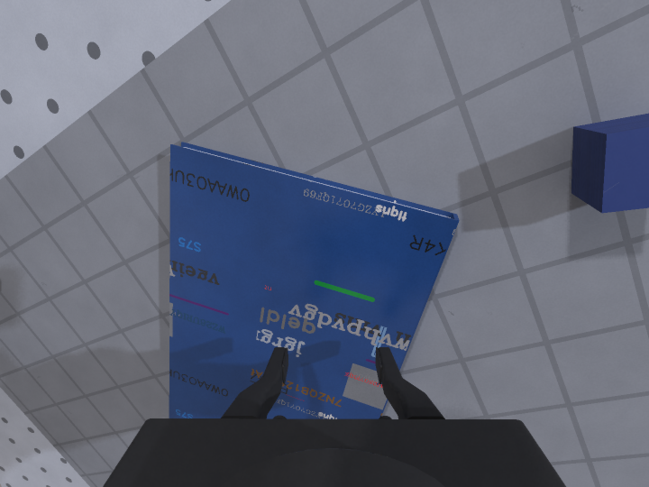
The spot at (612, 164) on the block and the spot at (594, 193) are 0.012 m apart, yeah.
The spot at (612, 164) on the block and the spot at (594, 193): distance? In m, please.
0.012
